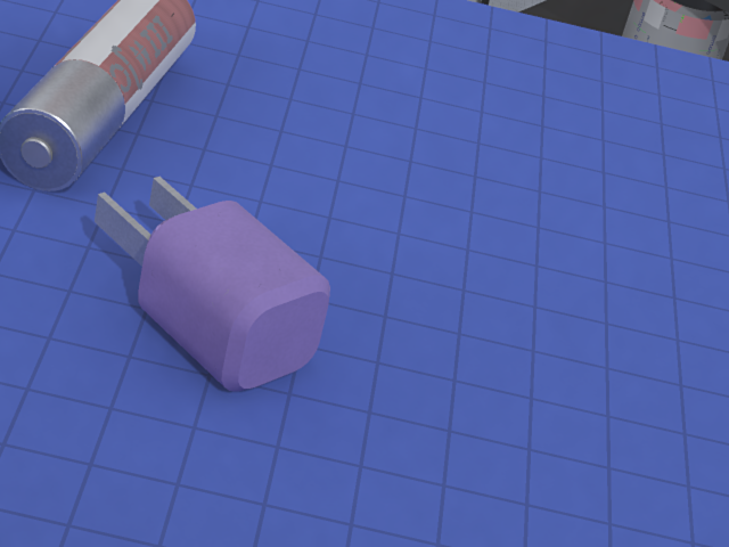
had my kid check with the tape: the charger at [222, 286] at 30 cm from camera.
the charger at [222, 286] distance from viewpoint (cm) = 30
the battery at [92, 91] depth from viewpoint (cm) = 35
